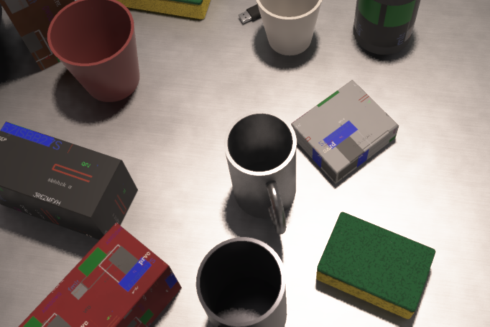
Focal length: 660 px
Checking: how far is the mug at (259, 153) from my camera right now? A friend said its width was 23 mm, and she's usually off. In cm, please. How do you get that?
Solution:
Real size ~ 6.3 cm
Opposite edges: (229, 172), (296, 172)
Apparent size = 296 - 229 = 67 px
Depth = focal length * real size / apparent size = 660 * 6.3 / 67 = 62.1 cm
